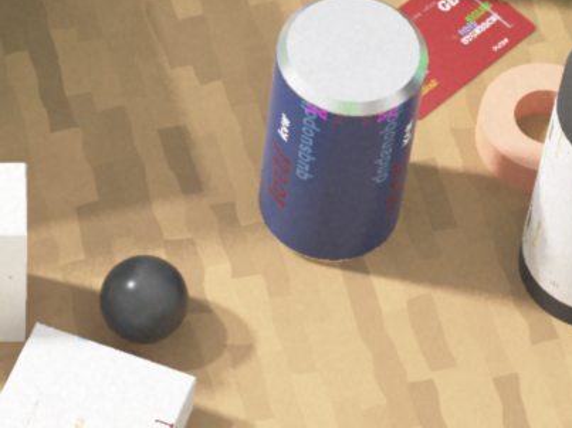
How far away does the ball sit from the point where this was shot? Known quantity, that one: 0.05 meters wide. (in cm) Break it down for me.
Real size ≈ 5.0 cm (your figure)
Opposite edges: (100, 299), (188, 299)
Apparent size = 188 - 100 = 88 px
Focal length ≈ 3100 px
Distance = focal length · real size / apparent size = 3100 · 5.0 / 88 = 176.1 cm
